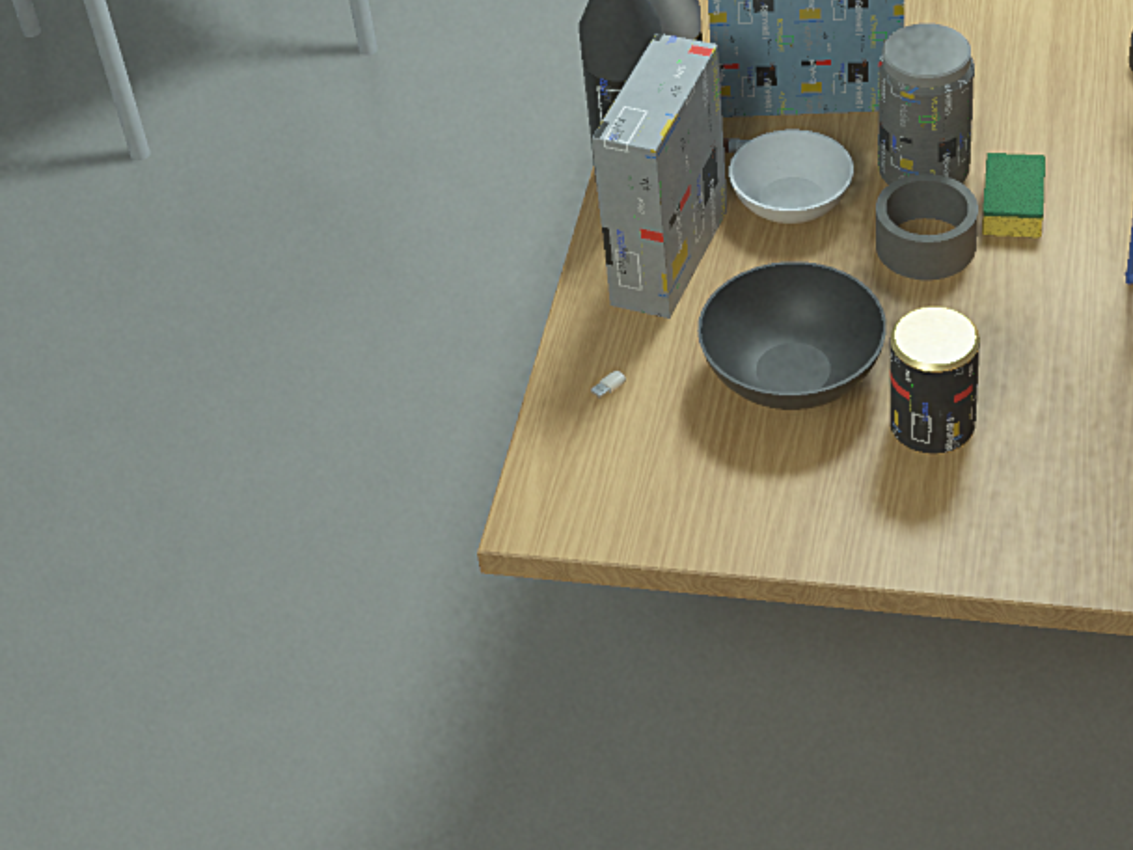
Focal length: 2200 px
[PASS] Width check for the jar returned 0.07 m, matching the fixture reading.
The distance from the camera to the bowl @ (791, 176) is 1.73 m.
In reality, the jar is 0.07 m wide.
